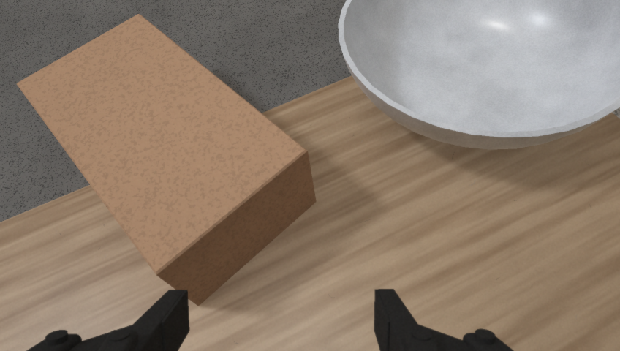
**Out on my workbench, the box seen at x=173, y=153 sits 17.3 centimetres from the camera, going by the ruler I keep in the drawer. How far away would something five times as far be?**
86.5 centimetres.

